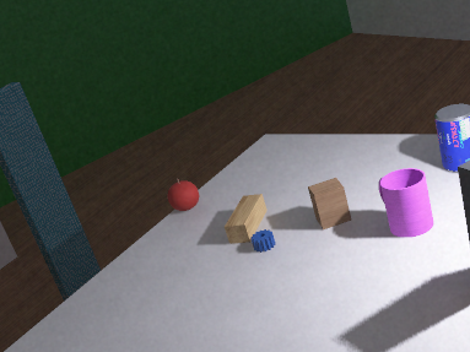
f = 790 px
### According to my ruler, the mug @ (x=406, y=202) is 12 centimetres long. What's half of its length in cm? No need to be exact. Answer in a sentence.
That comes to 6 centimetres.

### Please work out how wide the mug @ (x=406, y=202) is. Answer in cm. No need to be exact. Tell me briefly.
7 centimetres wide.

